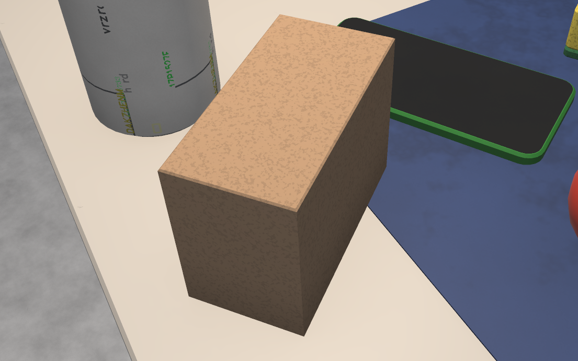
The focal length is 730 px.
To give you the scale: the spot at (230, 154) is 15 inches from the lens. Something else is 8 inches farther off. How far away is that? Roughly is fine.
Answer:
That would be 23 inches.
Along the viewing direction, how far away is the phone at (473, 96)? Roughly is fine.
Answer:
That's 22 inches.
